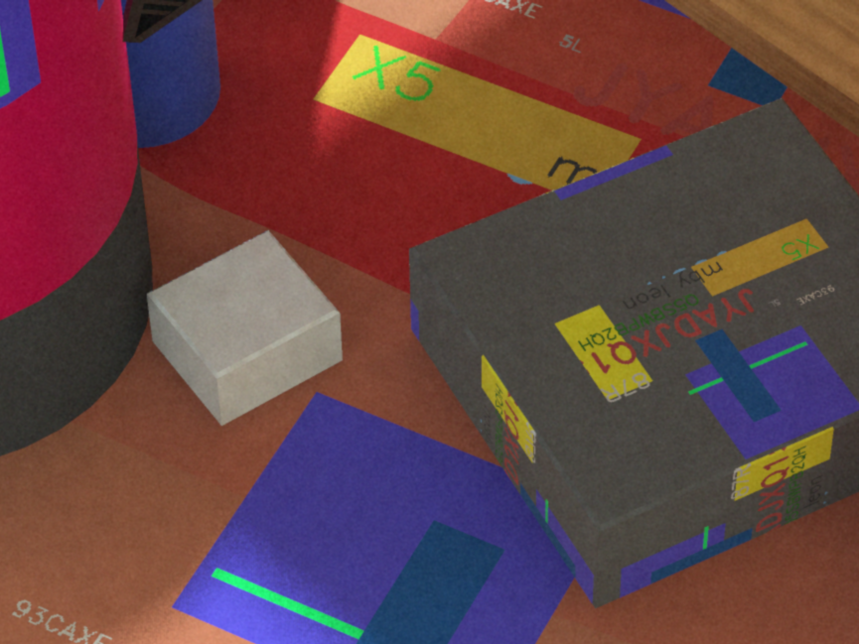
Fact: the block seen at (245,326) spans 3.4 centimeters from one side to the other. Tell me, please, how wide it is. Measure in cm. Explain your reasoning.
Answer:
Actual size = 3.4 cm (from the question)
So the width is 3.4 cm.
